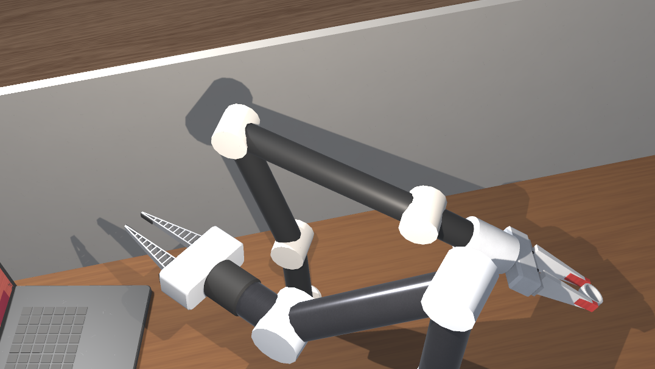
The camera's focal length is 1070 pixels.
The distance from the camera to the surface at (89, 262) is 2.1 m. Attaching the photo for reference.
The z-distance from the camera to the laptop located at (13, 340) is 1.8 m.
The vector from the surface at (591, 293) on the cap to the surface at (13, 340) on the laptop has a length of 0.9 m.
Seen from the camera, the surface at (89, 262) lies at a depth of 2.1 m.
